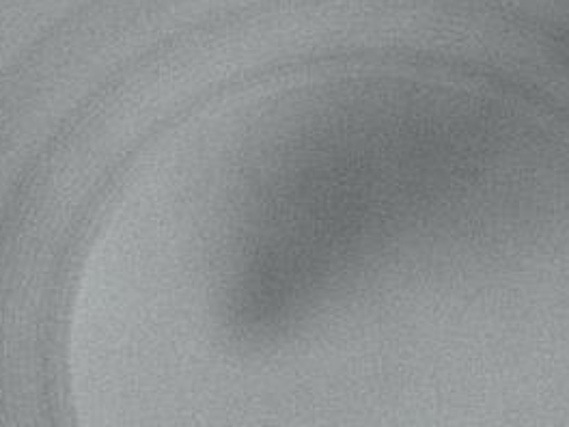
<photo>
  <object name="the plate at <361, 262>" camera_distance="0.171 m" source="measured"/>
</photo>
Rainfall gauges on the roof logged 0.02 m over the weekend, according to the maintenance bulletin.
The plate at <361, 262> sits 0.171 m from the camera.
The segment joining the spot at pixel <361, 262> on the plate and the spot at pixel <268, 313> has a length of 0.02 m.
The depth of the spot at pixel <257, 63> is 0.159 m.
